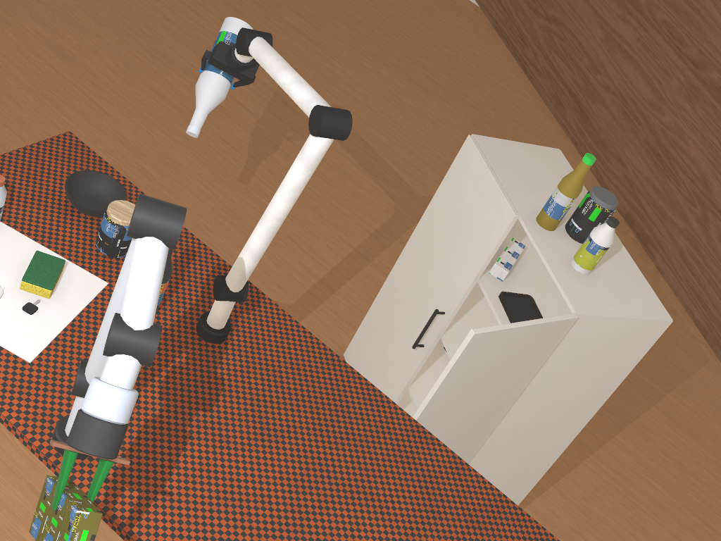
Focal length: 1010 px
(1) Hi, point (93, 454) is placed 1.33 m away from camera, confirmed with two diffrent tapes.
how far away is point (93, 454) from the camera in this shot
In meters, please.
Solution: 1.33
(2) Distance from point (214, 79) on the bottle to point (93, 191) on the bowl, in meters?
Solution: 0.38
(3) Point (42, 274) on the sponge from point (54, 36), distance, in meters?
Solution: 2.09
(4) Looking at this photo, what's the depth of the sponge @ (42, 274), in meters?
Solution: 1.98
